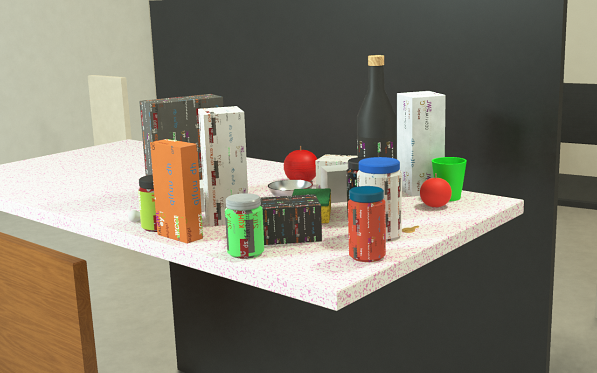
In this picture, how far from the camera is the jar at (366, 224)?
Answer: 123 cm
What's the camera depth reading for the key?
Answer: 140 cm
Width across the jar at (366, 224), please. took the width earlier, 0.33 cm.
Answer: Roughly 6 cm. The 0.33 cm figure must have the wrong number or unit.
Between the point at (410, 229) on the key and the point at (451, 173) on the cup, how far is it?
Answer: 22 cm
